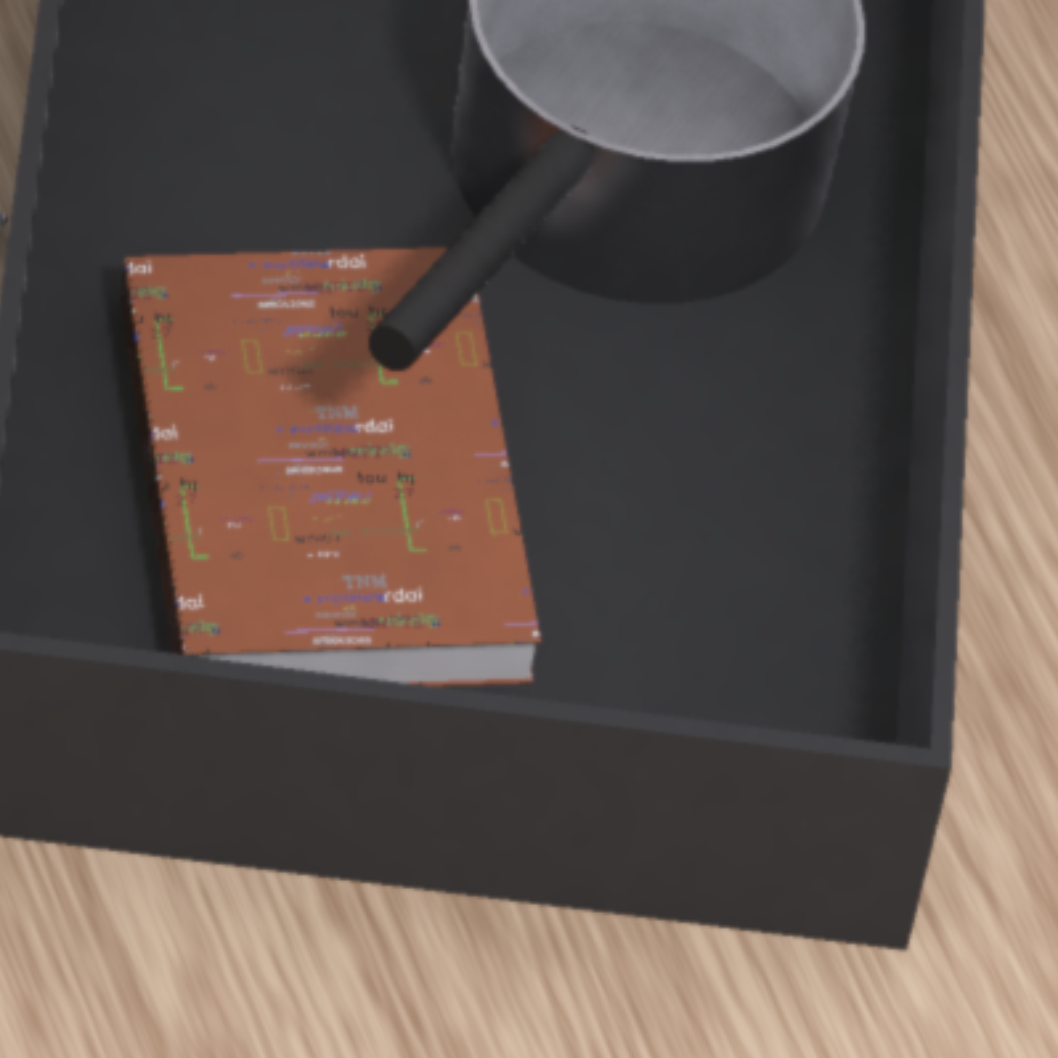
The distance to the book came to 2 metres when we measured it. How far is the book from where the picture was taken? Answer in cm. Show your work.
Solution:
Depth = 200.0 cm (from the question)
There's nothing to calculate: the depth is 200.0 cm.
